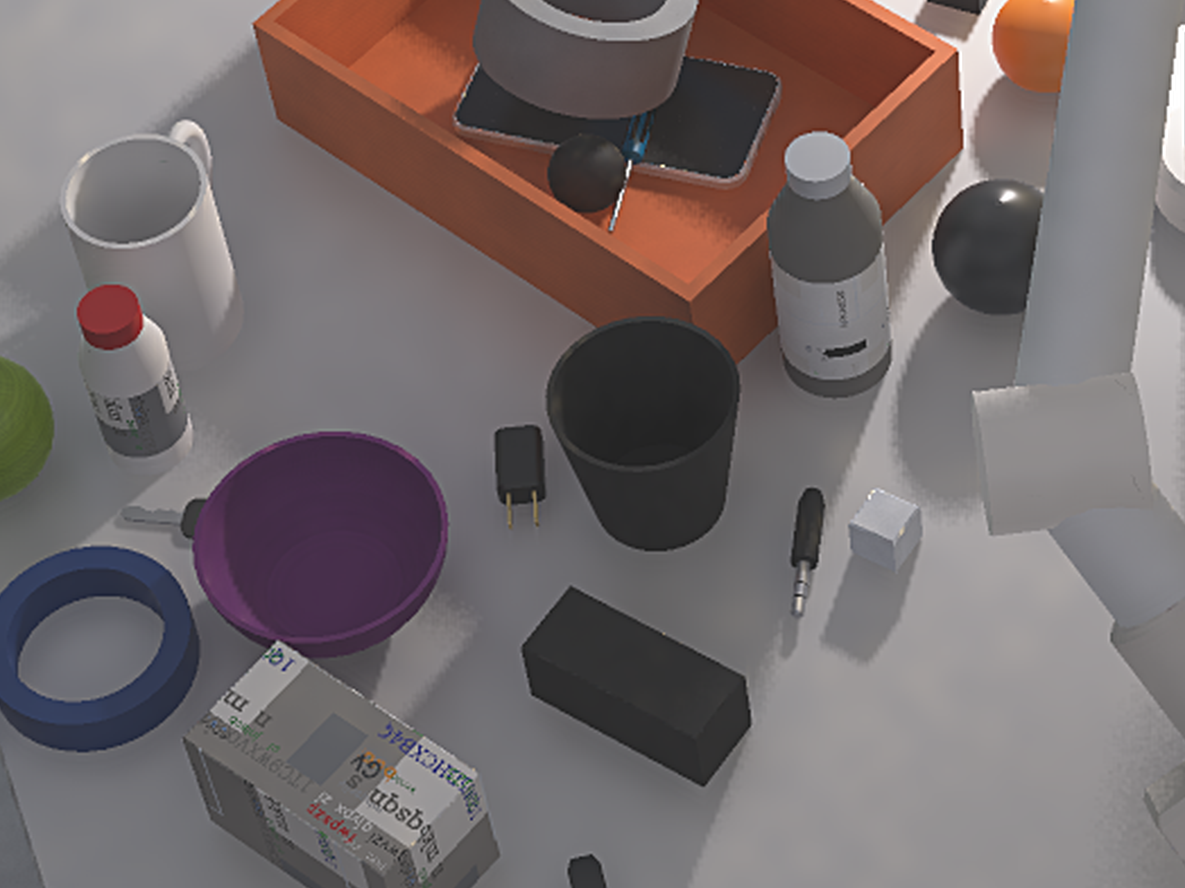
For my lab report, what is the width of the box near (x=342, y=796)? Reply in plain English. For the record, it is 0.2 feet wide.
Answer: For the box near (x=342, y=796), the width is 0.2 feet.
